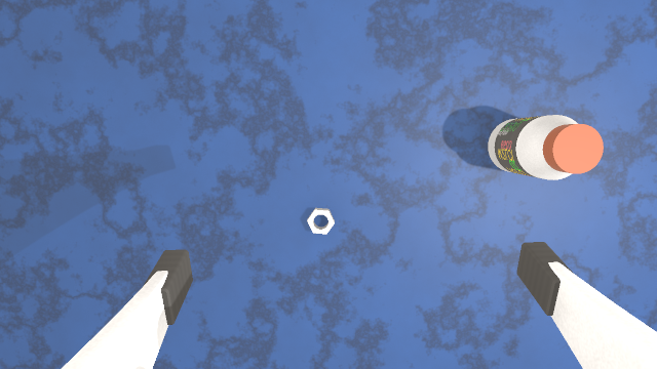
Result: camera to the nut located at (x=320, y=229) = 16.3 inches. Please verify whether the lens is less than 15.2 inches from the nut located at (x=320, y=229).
No
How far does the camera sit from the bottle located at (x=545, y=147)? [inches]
12.5 inches
